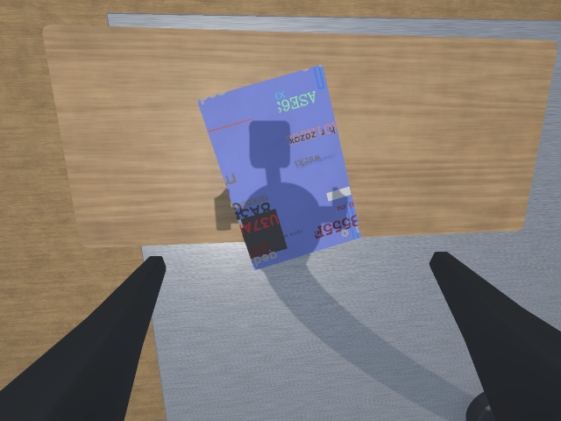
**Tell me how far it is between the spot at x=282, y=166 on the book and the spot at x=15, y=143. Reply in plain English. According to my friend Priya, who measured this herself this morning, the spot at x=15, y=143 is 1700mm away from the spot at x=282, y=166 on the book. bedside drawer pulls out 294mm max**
I'll go with the given 1700mm.

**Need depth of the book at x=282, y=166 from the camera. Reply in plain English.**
402mm from the camera.

